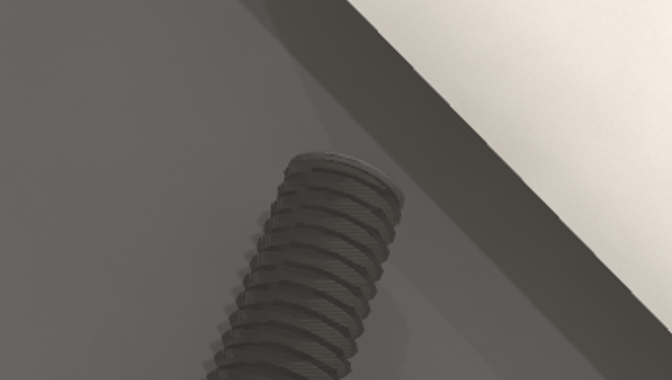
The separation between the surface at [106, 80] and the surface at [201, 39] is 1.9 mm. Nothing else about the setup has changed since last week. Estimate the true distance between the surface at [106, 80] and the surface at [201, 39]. About 1.9cm, going by the photo. Is 1.9 mm a typo?
